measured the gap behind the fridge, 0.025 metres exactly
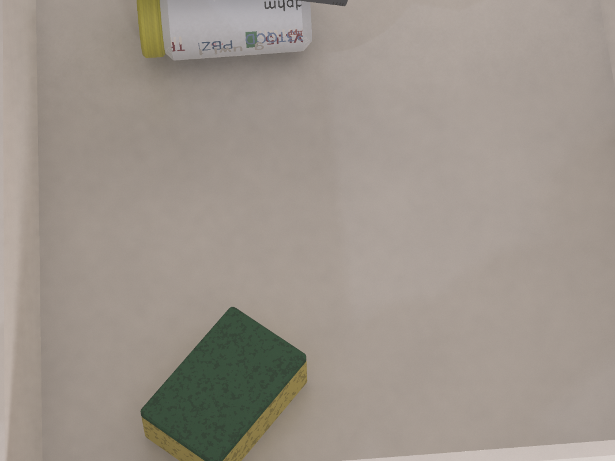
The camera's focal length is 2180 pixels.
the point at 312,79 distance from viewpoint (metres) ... 1.5
